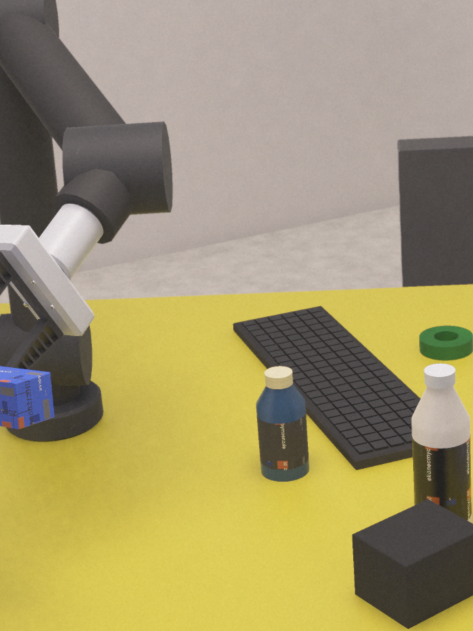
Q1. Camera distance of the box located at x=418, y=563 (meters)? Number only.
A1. 1.3

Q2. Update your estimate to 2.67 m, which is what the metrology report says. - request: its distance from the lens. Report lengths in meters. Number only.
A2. 2.67

